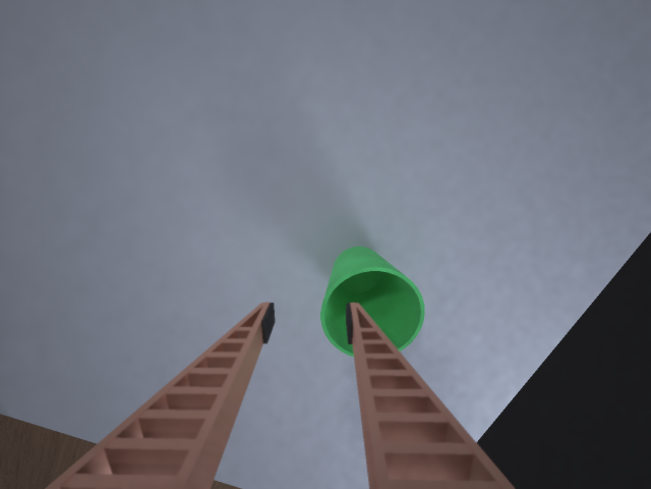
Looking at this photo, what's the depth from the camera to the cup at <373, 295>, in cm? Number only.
29
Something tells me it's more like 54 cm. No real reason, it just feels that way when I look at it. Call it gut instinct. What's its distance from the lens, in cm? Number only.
29
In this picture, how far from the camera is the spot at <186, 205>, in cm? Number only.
28
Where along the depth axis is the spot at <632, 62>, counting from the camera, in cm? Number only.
24
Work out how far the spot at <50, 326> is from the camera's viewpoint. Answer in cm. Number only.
32
